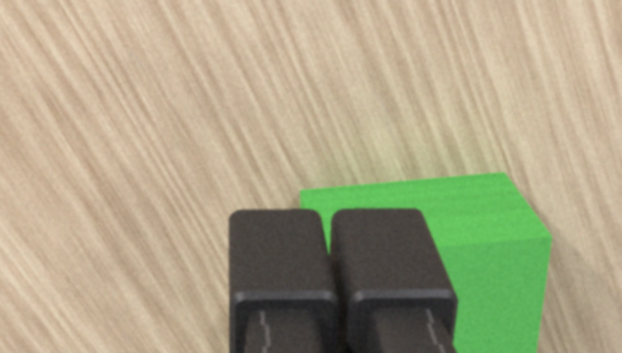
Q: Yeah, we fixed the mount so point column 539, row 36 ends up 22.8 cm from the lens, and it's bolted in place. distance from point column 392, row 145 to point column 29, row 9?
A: approx. 9.9 cm
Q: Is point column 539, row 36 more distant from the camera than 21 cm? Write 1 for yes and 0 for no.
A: 1
